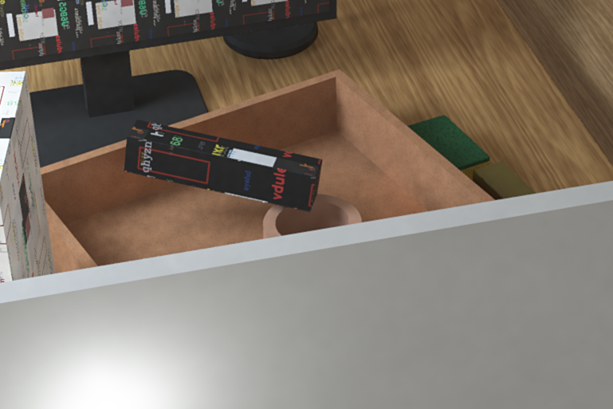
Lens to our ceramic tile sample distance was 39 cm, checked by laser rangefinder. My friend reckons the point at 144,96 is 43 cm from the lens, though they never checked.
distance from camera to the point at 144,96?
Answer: 202.4 cm, roughly.
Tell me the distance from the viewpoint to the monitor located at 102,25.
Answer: Looks like 191.3 cm.
